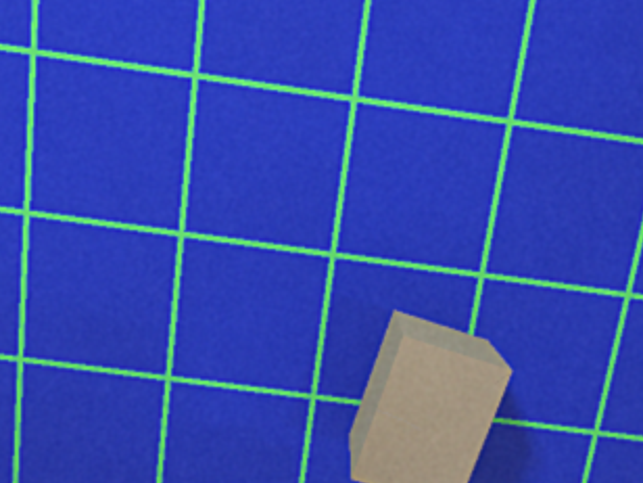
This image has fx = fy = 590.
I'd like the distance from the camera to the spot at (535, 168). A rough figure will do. approx. 18 cm
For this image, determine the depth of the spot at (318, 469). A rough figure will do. approx. 20 cm
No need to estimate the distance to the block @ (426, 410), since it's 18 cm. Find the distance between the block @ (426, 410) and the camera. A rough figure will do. 18 cm
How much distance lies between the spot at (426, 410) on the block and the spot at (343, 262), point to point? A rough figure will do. approx. 6 cm
